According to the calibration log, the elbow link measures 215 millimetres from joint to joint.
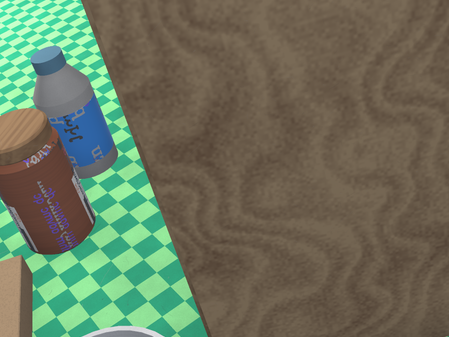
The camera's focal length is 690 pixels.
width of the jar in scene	64 millimetres
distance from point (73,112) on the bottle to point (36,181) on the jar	109 millimetres
